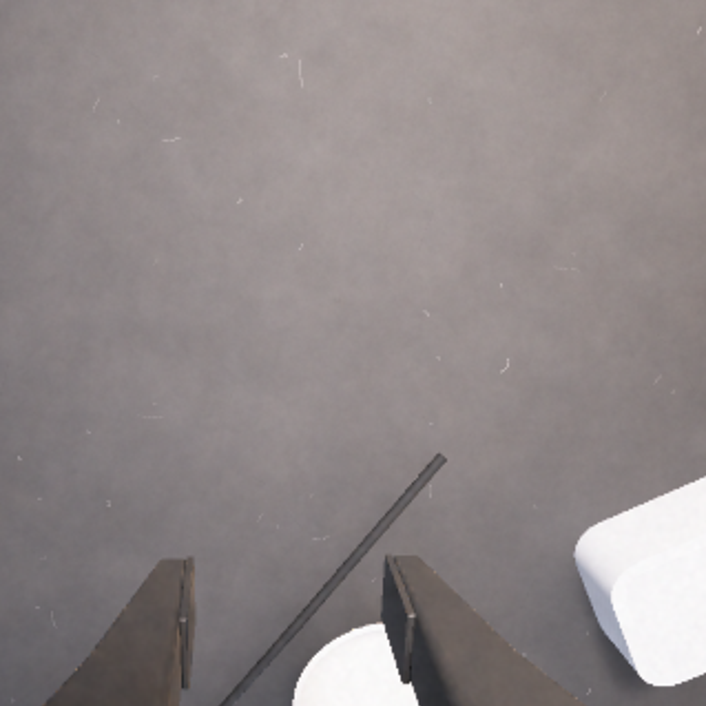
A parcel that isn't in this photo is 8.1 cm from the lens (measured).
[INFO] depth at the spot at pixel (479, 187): 30 cm.
